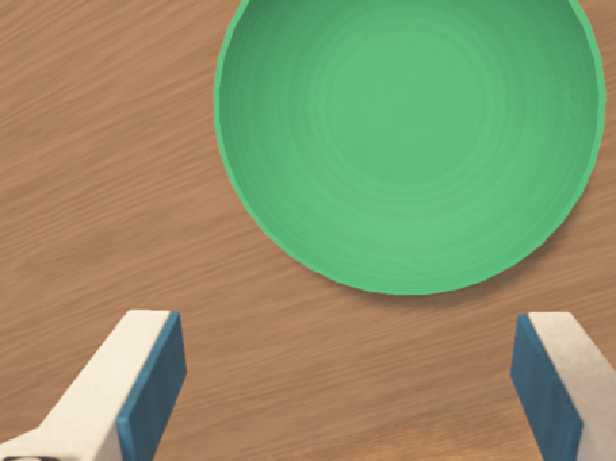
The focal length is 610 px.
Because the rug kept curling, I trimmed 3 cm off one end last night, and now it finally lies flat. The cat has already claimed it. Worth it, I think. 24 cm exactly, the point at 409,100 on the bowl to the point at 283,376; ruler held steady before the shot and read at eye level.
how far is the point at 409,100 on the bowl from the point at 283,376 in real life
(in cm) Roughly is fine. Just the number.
24
